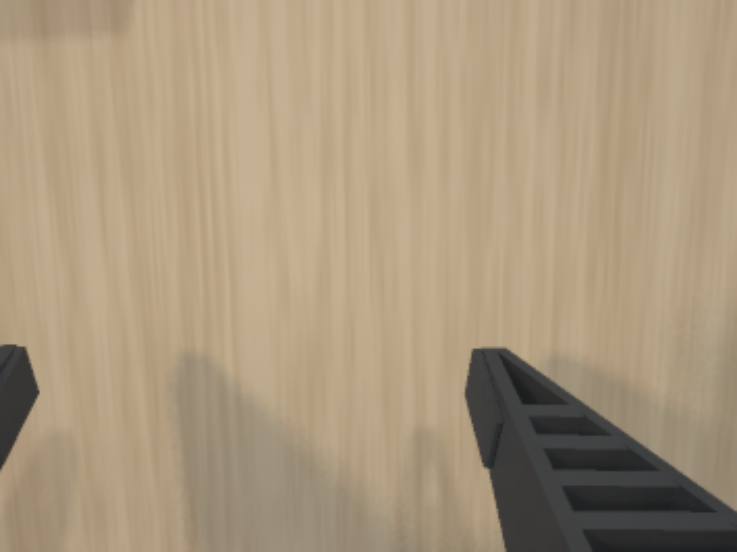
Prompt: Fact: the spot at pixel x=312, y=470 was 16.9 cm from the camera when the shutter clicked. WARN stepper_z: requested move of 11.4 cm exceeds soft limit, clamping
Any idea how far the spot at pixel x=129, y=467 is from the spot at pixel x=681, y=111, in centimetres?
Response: 16 cm

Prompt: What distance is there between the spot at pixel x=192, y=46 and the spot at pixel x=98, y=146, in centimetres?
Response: 3.3 cm

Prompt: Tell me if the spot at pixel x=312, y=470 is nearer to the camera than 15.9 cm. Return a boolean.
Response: false

